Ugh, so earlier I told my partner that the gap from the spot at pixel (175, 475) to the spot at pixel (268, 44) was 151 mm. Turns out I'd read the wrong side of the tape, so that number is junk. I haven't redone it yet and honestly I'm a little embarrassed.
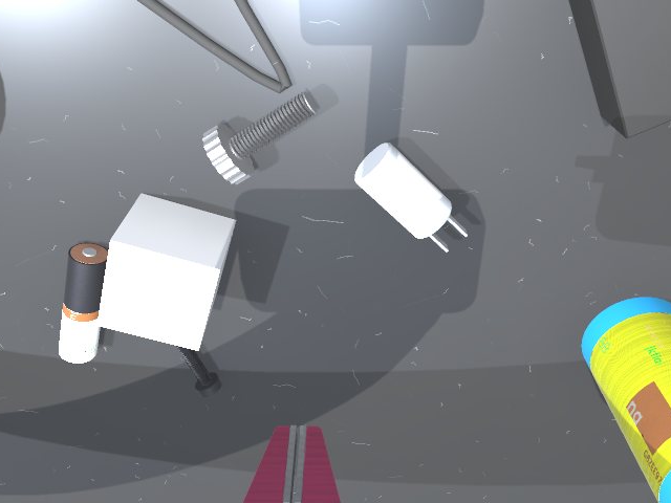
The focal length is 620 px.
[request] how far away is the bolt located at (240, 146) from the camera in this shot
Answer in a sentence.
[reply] Relative to the camera, the bolt located at (240, 146) sits at a depth of 288 mm.
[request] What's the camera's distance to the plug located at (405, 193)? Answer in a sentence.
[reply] The distance from the camera to the plug located at (405, 193) is 293 mm.
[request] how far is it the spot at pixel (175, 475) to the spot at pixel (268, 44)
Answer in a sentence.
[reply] A string stretched from the spot at pixel (175, 475) to the spot at pixel (268, 44) would measure 304 mm.
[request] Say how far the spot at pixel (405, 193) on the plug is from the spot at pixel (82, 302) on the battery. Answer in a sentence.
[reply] The spot at pixel (405, 193) on the plug and the spot at pixel (82, 302) on the battery are 182 mm apart.
